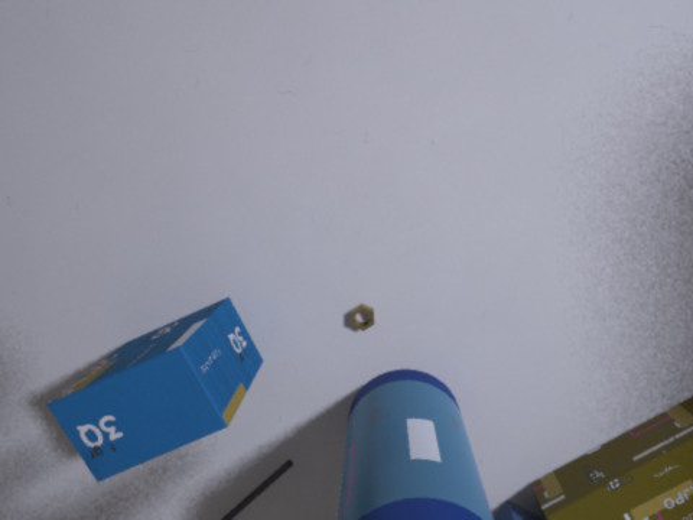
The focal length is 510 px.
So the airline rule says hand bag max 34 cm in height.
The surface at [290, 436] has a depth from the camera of 31.8 cm.
